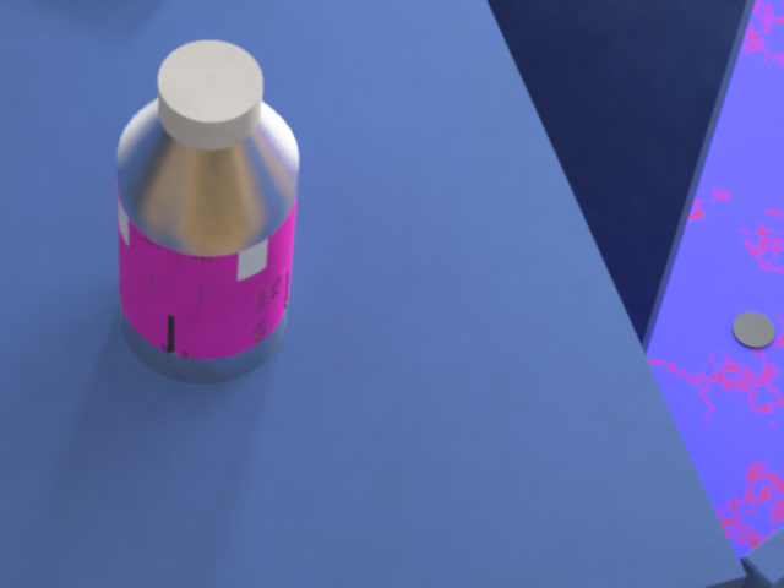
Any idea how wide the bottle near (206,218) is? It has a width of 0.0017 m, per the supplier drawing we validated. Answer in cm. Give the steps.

0.0017 m can't be right, so I'll go by the picture.
Distance from the camera ≈ 74.1 cm
Opposite edges: (118, 212), (294, 212)
Size in the image = 294 - 118 = 176 px
Focal length ≈ 2470 px
Real size = distance from the camera * size in the image / focal length = 74.1 * 176 / 2470 = 5.3 cm
